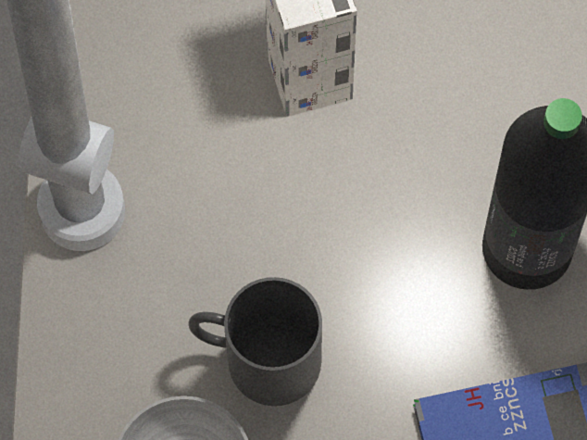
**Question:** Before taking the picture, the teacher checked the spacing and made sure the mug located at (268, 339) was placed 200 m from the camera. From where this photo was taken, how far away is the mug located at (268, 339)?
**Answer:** That 200 m doesn't fit this picture. I'd estimate 203 cm.

